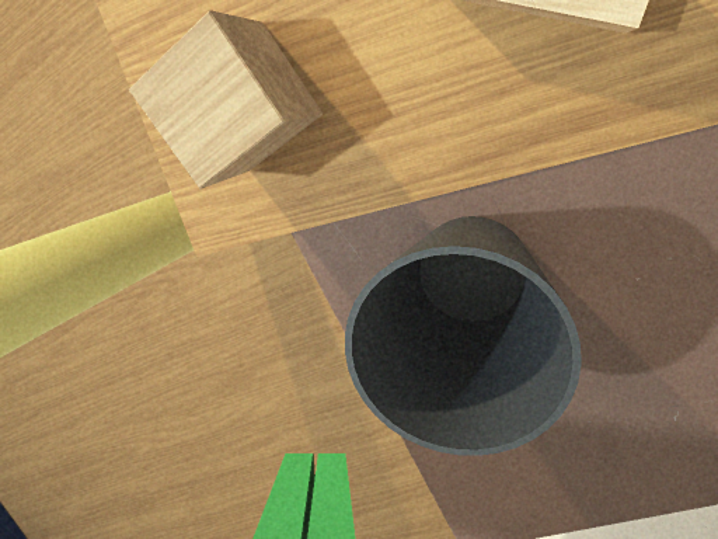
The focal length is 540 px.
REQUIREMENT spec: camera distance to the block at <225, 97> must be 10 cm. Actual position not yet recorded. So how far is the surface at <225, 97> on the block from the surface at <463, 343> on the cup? It comes to 17.4 cm.
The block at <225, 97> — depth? That's 24.6 cm.
